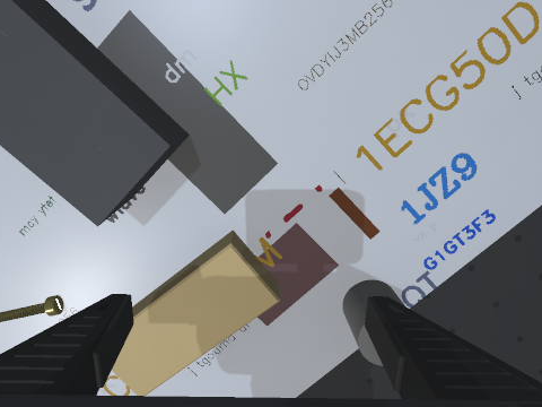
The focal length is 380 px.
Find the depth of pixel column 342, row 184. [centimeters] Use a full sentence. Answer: In camera coordinates, pixel column 342, row 184 has a depth of 21.5 centimeters.
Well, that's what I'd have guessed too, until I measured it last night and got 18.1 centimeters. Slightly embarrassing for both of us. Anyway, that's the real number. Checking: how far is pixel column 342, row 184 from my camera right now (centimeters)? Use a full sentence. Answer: Measured from the camera, pixel column 342, row 184 is 18.1 centimeters away.
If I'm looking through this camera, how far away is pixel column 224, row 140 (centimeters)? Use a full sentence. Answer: The camera is separated from pixel column 224, row 140 by 17.3 centimeters.
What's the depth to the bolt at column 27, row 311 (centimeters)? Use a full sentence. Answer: Relative to the camera, the bolt at column 27, row 311 sits at a depth of 18.2 centimeters.
